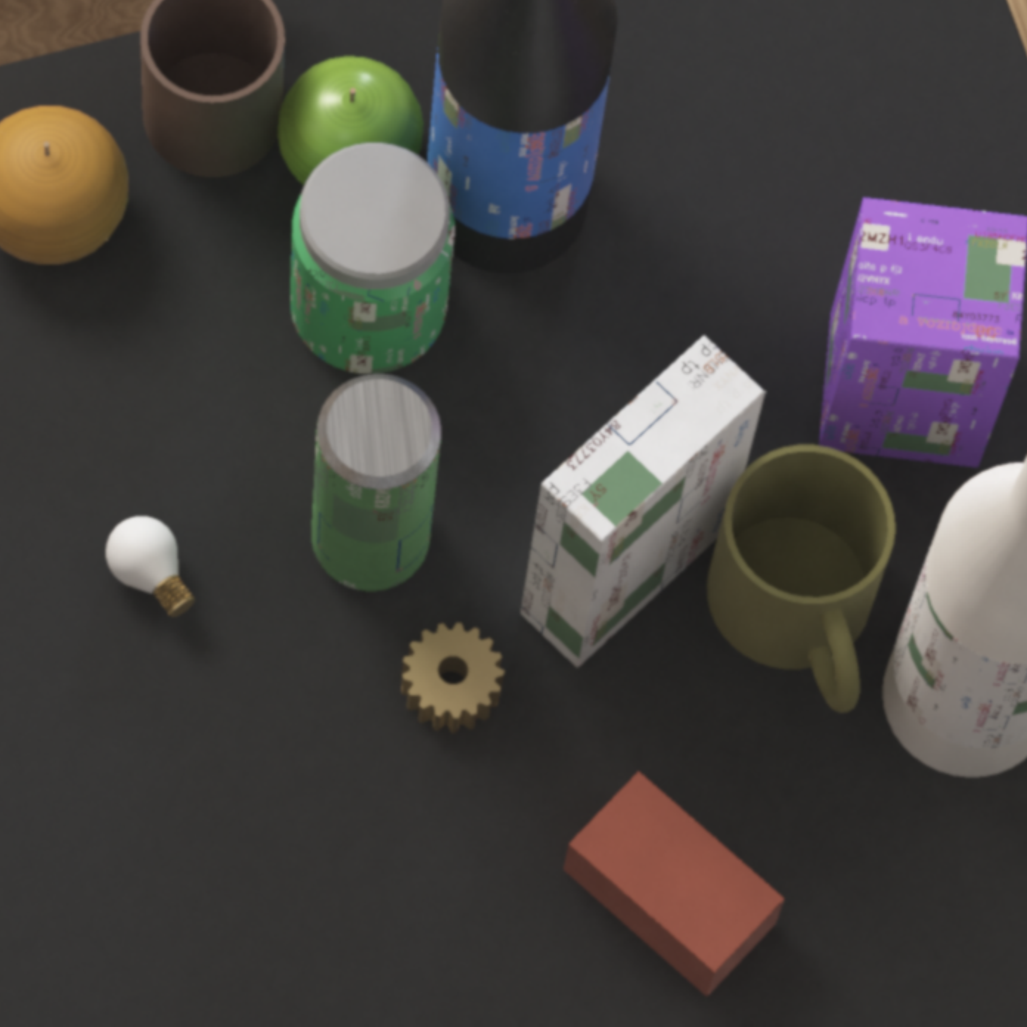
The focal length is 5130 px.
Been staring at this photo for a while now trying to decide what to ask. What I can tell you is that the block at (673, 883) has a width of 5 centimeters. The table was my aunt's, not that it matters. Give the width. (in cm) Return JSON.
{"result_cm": 5}
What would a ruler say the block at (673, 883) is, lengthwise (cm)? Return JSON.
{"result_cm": 8}
